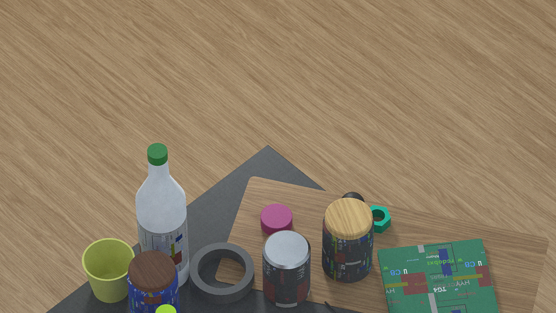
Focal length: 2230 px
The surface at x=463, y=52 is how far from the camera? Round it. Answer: ~489 centimeters
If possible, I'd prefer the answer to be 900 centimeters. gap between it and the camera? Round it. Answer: ~489 centimeters
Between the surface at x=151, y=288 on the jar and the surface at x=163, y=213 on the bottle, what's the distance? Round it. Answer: ~11 centimeters
